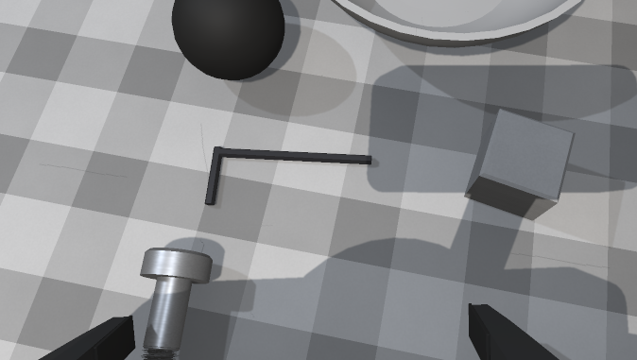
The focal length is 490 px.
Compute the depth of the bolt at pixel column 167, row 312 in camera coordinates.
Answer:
16.4 centimetres
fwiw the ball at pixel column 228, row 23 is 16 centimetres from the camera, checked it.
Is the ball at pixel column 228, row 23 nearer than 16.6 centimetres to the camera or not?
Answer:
Yes
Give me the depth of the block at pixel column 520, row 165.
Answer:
14.9 centimetres
